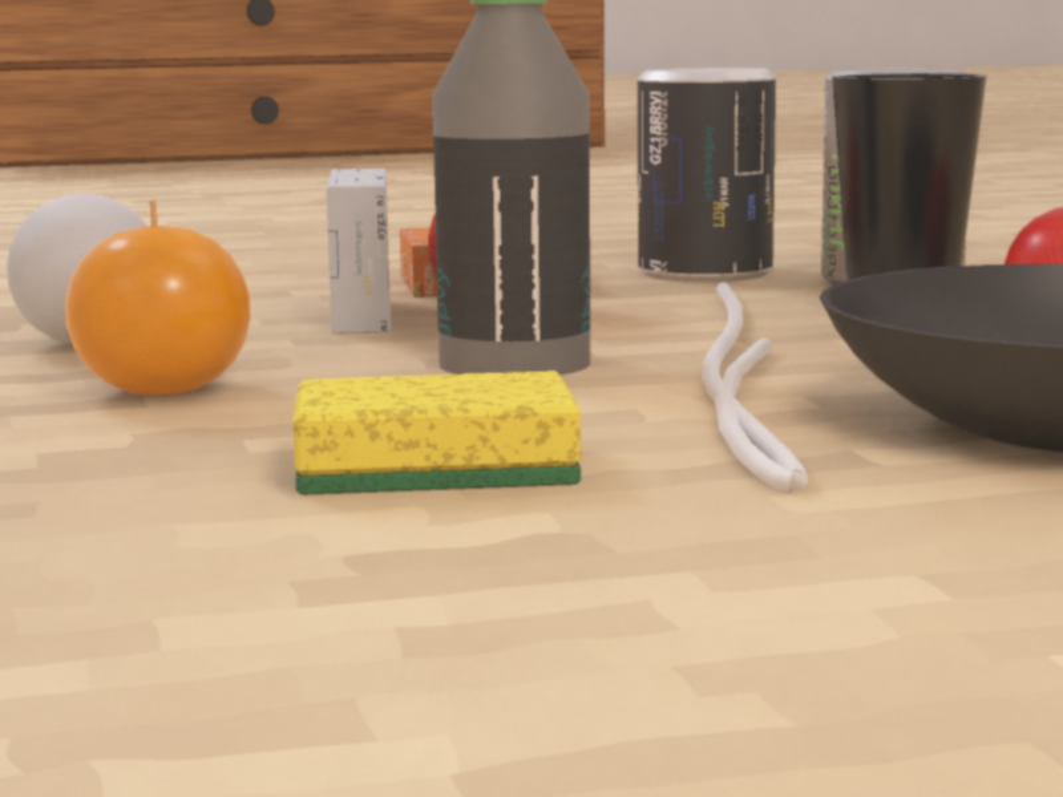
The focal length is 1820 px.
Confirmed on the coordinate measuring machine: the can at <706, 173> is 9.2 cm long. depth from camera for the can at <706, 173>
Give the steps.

Physical span ≈ 9.2 cm (from the question)
Edge pixels: (706, 68), (706, 282)
Span in the image = 282 − 68 = 214 px
Depth = focal length × physical span / span in the image = 1820 × 9.2 / 214 = 78.2 cm
